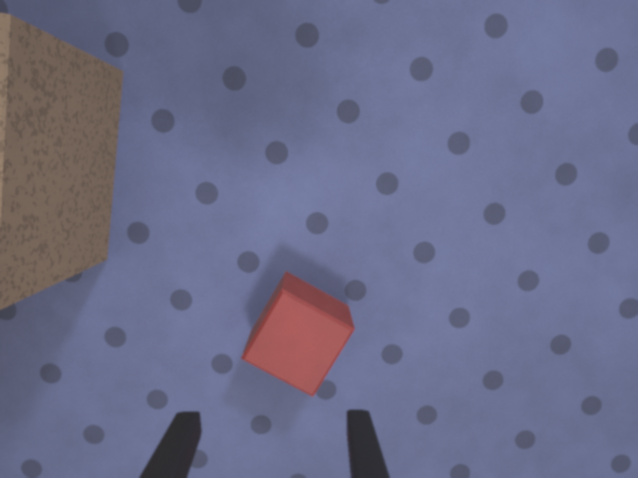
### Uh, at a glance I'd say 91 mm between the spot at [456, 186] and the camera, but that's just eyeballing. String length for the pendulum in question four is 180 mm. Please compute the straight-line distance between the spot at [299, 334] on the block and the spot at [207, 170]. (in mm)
95 mm

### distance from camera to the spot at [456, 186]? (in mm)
241 mm

